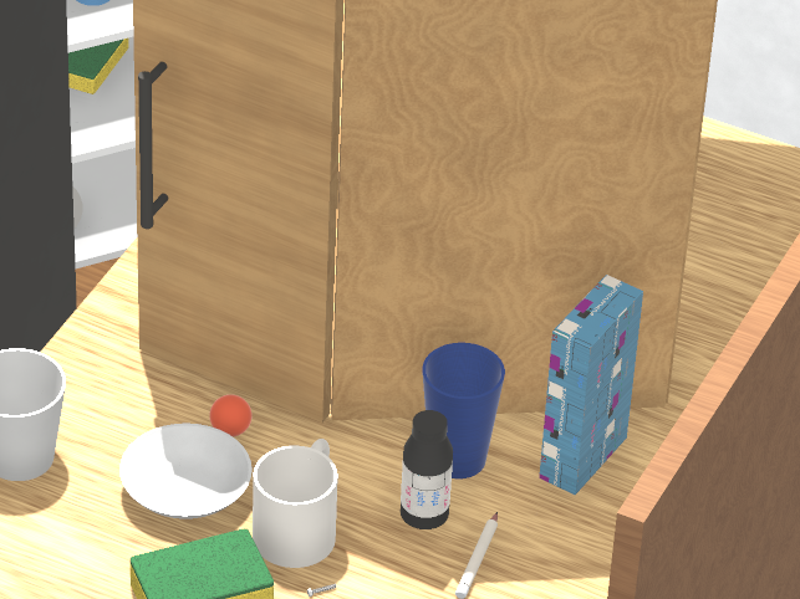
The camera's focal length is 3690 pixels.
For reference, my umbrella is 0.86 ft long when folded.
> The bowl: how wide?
0.4 ft
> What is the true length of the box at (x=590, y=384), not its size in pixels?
0.6 ft
